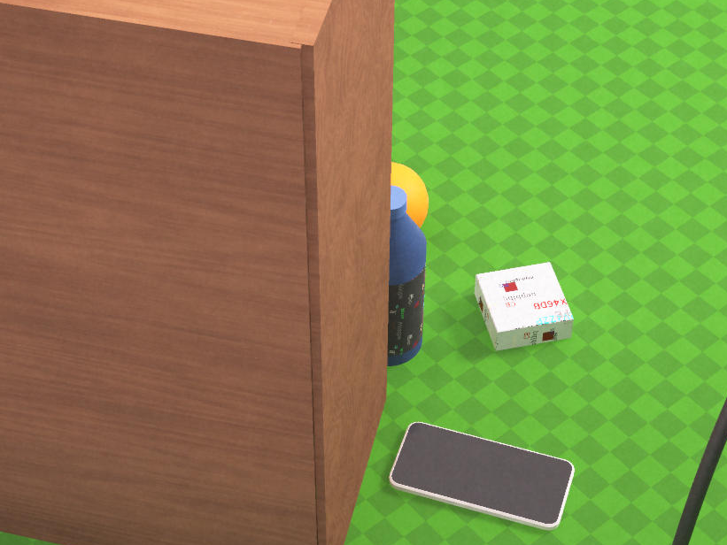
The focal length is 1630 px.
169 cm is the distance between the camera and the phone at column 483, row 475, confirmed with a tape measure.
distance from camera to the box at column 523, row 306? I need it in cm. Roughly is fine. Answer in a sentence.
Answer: That's 181 cm.
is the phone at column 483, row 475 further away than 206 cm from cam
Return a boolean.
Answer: false
